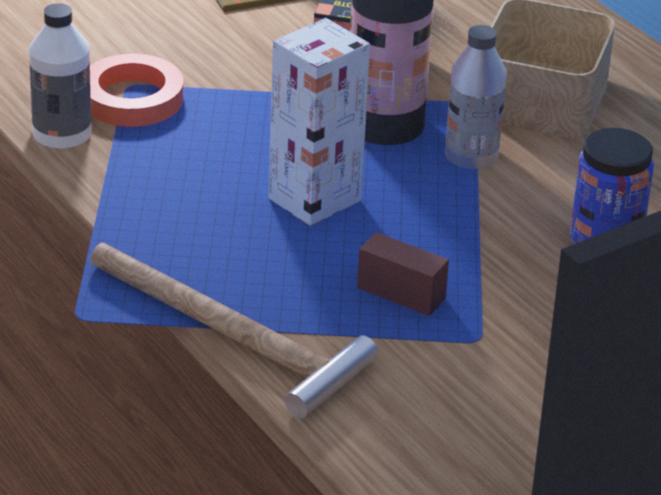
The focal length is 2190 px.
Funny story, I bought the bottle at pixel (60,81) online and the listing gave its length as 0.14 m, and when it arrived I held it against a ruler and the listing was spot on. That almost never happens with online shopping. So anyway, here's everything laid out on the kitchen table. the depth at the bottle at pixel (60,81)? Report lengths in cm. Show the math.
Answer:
Real span: about 14.0 cm (as stated)
Edge pixels: (57, 3), (62, 147)
Span in pixels = sqrt((62 - 57)^2 + (147 - 3)^2) = 144 px
Depth = focal length * real span / span in pixels = 2190 * 14.0 / 144 = 212.9 cm
